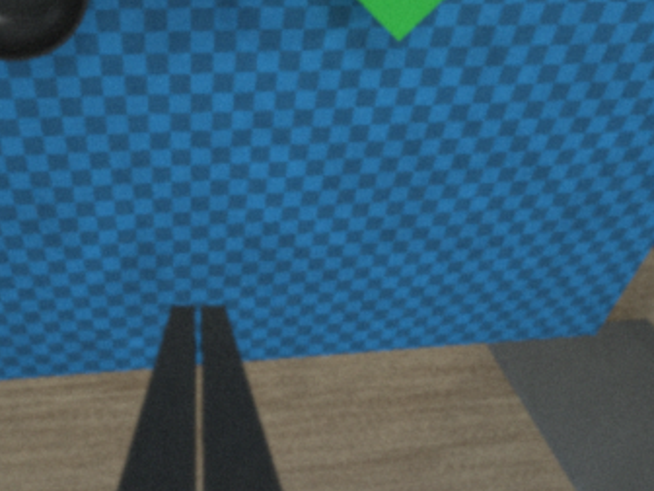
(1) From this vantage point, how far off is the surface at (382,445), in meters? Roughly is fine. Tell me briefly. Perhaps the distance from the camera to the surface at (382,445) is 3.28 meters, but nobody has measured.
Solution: Measured from the camera, the surface at (382,445) is 2.45 meters away.
